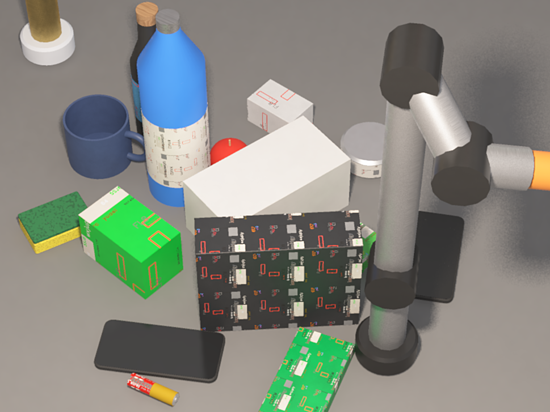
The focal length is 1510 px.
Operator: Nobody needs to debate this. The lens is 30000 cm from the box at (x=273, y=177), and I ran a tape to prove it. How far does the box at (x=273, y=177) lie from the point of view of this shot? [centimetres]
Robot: Roughly 201 cm. The 30000 cm figure must have the wrong number or unit.
